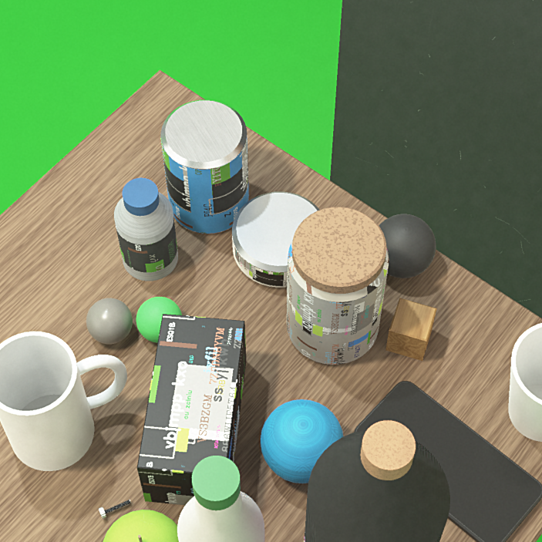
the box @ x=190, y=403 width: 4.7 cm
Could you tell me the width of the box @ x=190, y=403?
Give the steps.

Physical size = 4.7 cm, as given
There's nothing to calculate: the width is 4.7 cm.
